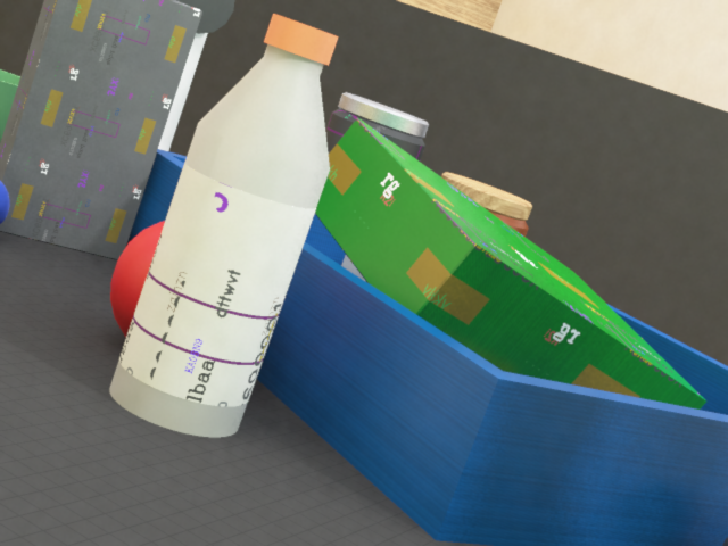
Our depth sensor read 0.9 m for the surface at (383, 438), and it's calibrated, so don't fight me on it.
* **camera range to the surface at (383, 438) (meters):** 0.9
